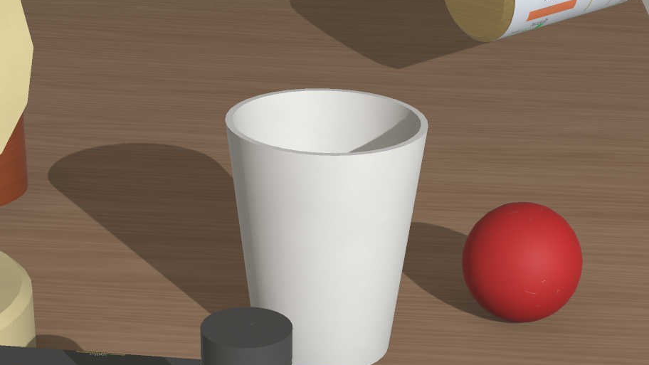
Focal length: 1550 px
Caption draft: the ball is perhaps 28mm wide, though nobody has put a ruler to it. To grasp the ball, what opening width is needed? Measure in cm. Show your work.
Depth ≈ 71.7 cm
Endpoints: (462, 262), (582, 262)
Span in the image = 582 - 462 = 120 px
True span = depth · span in the image / focal length = 71.7 · 120 / 1550 = 5.6 cm
